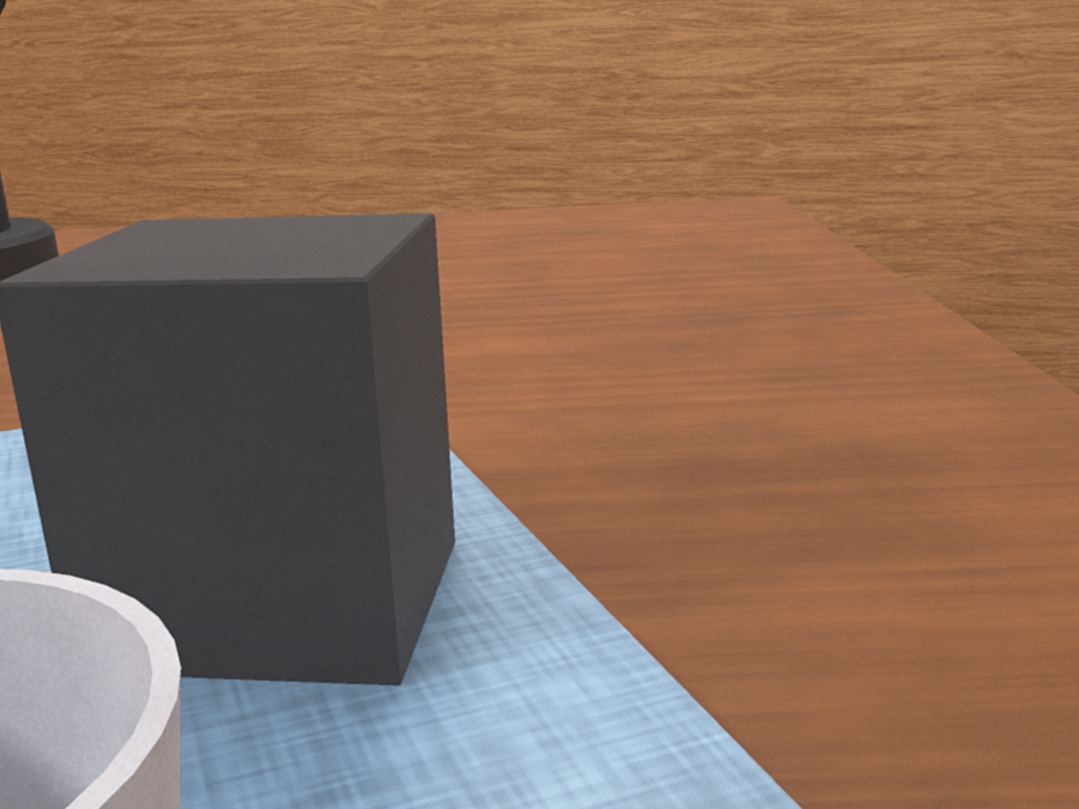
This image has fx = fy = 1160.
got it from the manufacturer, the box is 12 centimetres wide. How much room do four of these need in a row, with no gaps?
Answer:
That comes to 48 centimetres.
